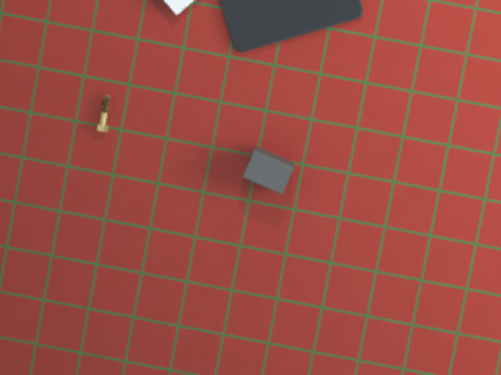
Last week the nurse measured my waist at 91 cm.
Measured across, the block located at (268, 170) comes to 5 cm.
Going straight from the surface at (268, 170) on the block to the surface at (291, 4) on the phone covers 18 cm.
